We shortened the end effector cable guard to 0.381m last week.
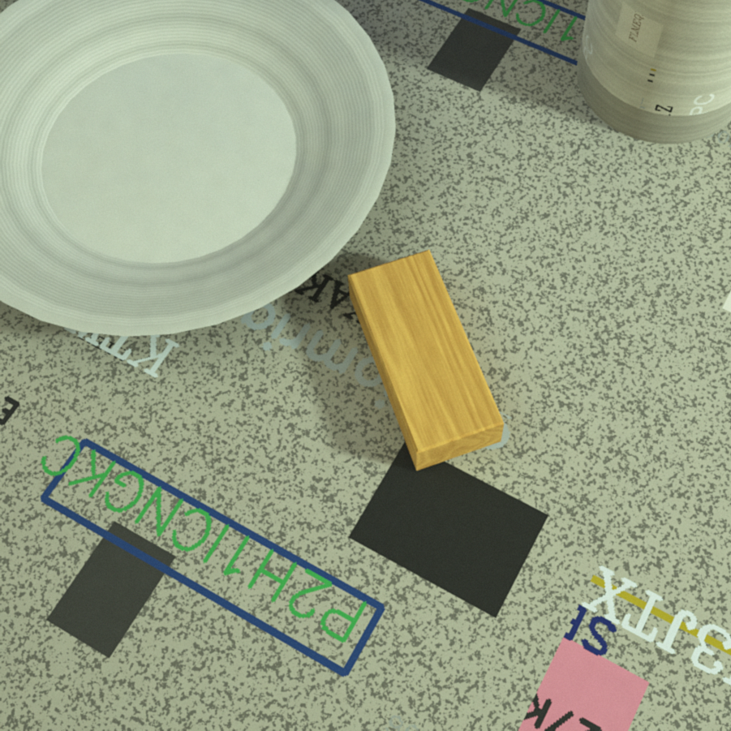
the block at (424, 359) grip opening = 0.027m.
